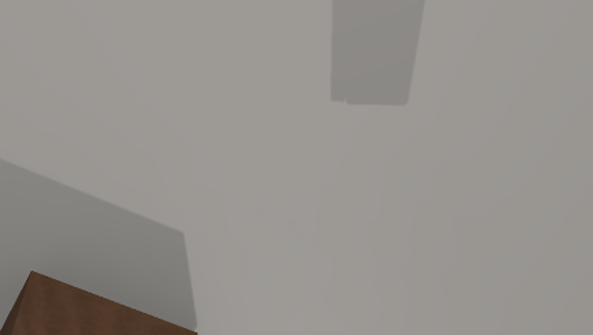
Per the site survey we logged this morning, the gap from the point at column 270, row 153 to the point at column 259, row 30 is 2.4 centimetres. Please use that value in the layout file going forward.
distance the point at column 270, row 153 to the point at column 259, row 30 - 2.4 centimetres
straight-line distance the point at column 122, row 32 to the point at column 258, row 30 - 2.2 centimetres
